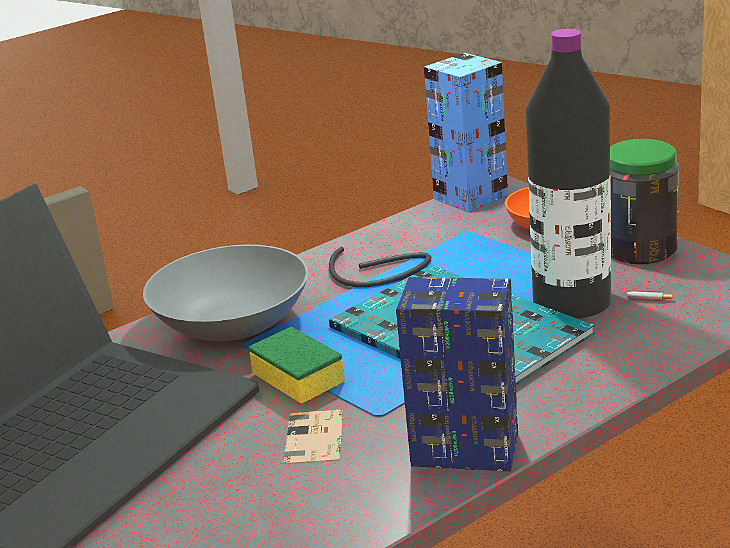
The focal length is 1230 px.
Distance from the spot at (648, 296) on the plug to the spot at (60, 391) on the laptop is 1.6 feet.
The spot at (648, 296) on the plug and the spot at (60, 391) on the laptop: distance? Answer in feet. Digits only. 1.6
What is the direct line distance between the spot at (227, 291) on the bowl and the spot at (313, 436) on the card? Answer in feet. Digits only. 0.8
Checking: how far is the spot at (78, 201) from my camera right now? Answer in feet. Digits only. 7.4
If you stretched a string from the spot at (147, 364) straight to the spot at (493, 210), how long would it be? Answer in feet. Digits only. 1.3
